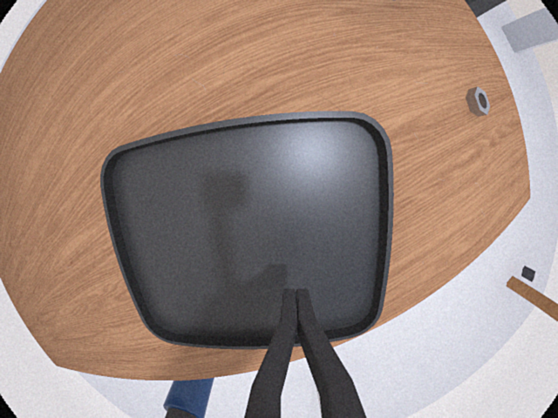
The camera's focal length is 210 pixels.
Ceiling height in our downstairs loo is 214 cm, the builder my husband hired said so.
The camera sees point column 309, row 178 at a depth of 17 cm.
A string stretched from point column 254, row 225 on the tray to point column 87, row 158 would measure 21 cm.
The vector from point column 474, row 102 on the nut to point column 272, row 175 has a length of 26 cm.
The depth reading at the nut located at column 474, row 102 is 14 cm.
